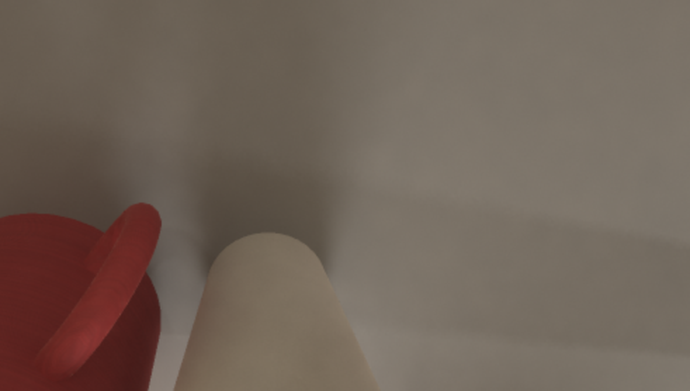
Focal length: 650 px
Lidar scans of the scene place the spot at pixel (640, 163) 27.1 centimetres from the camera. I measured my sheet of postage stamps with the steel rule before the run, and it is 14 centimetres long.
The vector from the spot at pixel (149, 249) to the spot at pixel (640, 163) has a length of 19.6 centimetres.
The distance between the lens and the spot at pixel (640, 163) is 27.1 centimetres.
